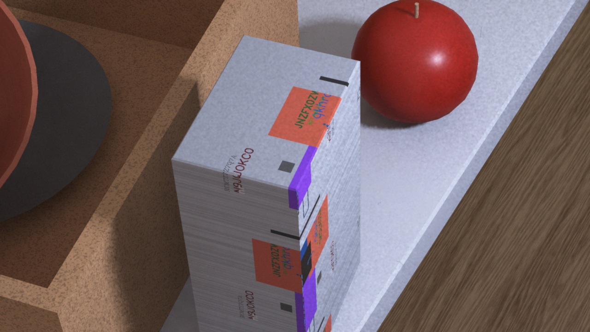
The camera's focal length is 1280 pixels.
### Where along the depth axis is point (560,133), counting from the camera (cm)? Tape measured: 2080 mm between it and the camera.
208 centimeters

